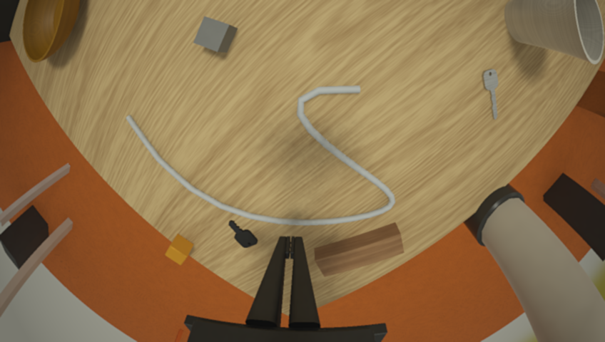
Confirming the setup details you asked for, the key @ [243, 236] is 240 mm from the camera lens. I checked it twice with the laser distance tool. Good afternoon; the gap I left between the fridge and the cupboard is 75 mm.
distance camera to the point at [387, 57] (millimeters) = 161
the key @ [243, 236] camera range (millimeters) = 240
